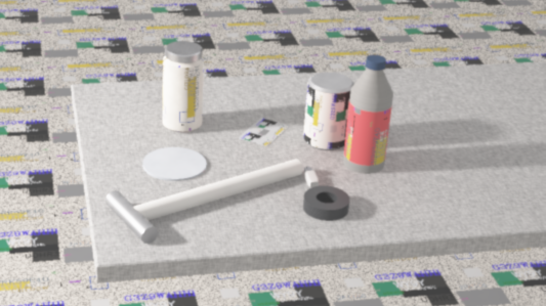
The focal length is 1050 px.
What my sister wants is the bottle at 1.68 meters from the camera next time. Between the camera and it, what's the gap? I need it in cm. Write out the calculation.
True size: about 6.2 cm
Edges: (348, 111), (389, 116)
Size in pixels = sqrt((389 - 348)^2 + (116 - 111)^2) = 41 px
Depth = focal length * true size / size in pixels = 1050 * 6.2 / 41 = 158.8 cm
